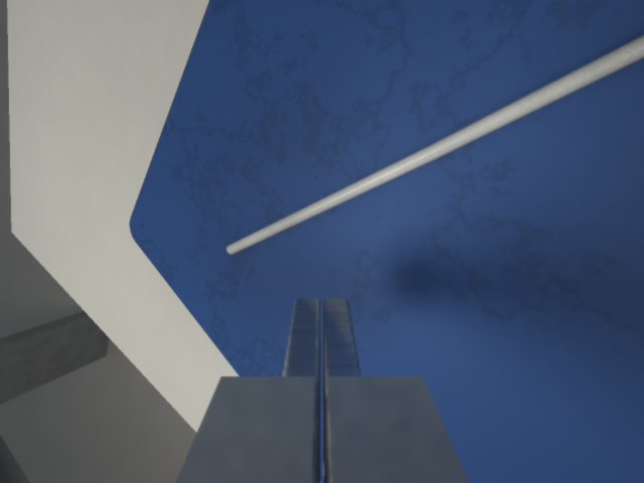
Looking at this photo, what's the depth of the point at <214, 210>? 0.17 m
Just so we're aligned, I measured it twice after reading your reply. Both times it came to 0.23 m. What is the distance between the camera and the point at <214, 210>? 0.23 m
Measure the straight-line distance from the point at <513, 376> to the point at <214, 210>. 0.2 m
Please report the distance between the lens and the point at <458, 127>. 0.14 m
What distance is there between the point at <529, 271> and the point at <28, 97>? 0.46 m
